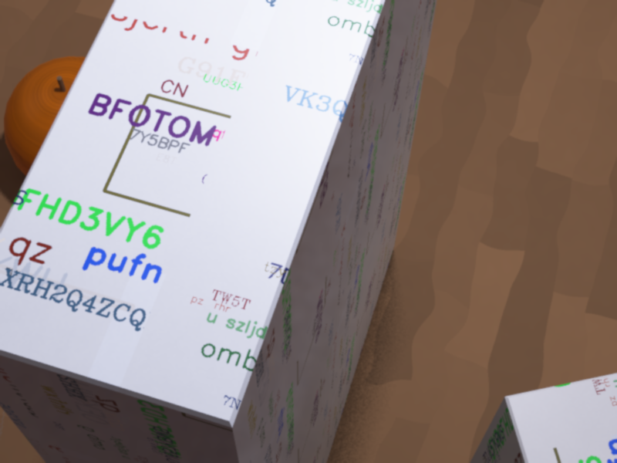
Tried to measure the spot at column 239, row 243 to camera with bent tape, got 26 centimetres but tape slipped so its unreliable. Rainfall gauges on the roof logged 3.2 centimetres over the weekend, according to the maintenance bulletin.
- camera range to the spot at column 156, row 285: 20.9 centimetres
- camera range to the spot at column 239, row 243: 21.3 centimetres
